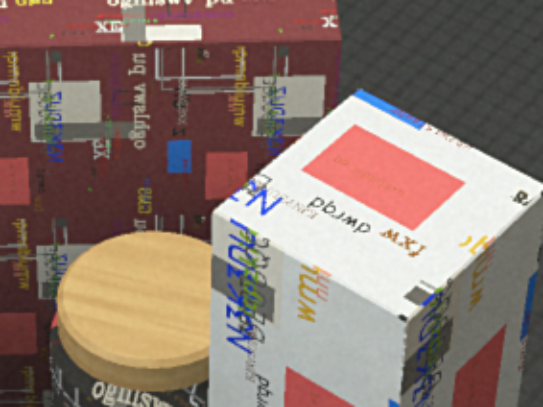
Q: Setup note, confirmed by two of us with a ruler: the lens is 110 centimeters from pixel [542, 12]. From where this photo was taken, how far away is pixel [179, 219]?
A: around 85.6 centimeters
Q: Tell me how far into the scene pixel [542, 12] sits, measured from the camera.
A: 110 centimeters
